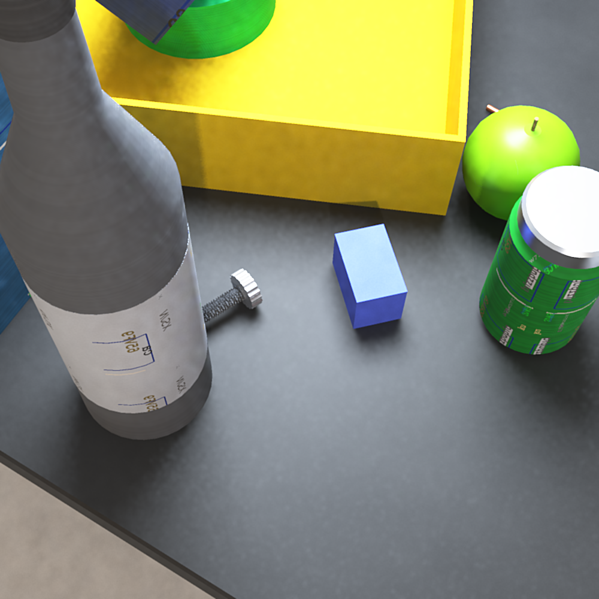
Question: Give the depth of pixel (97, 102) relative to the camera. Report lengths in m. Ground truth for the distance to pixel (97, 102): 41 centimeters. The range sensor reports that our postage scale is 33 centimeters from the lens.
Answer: 0.41 meters

